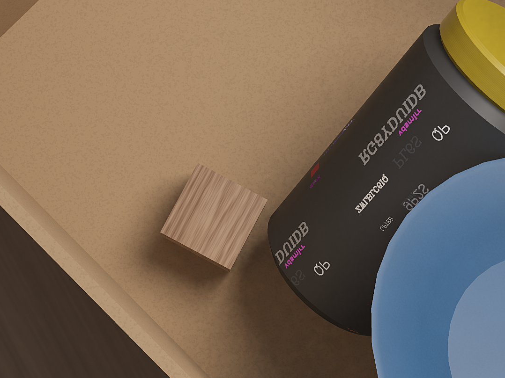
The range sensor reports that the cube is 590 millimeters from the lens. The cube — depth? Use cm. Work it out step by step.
Depth ≈ 59.0 cm, as given
So the depth is 59.0 cm.
